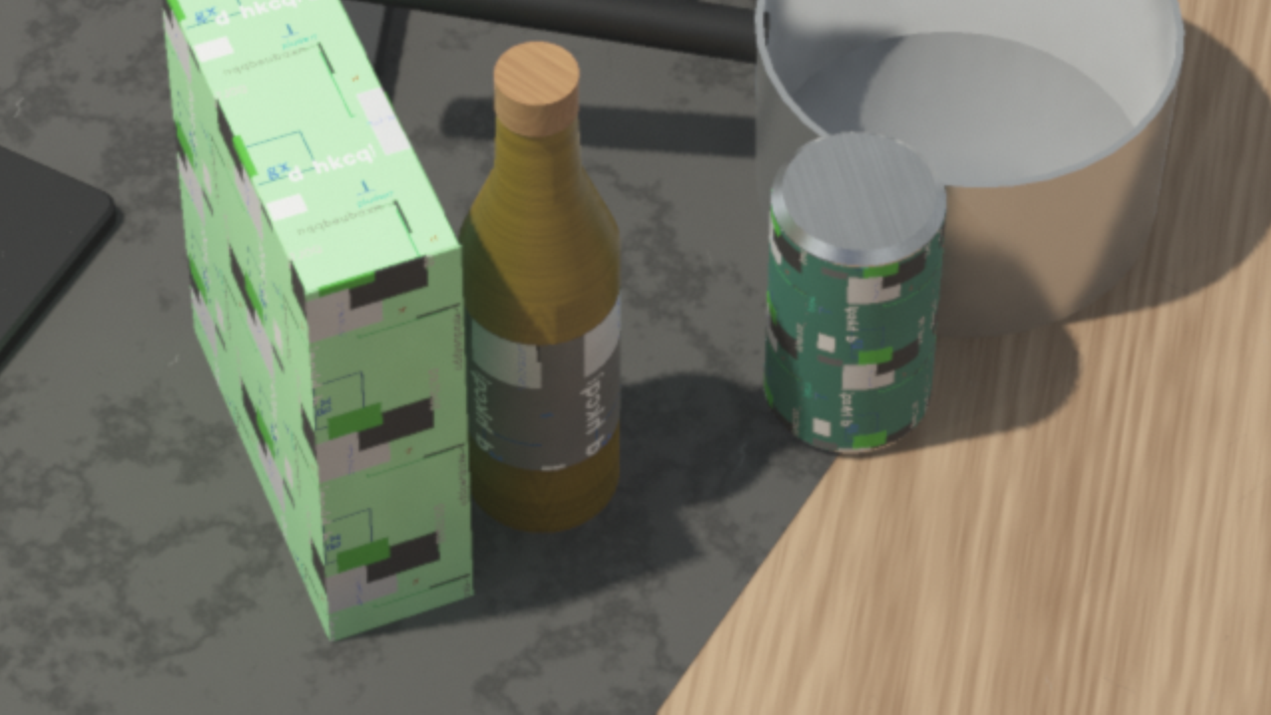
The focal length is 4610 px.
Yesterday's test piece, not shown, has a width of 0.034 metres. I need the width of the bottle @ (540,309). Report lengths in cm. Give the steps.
Depth ≈ 168.7 cm
Edge pixels: (463, 290), (620, 284)
Span in pixels = √((620 - 463)² + (290 - 284)²) = 157 px
Physical span = depth · span in pixels / focal length = 168.7 · 157 / 4610 = 5.7 cm
